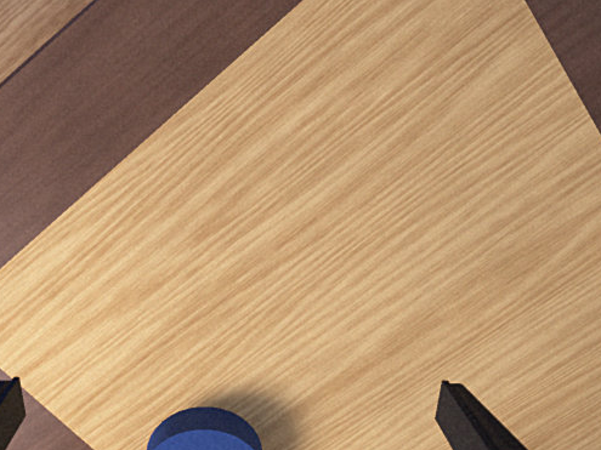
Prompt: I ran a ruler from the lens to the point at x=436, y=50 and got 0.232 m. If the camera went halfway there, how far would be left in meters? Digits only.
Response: 0.116

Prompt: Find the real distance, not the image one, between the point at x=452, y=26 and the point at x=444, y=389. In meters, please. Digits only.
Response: 0.167

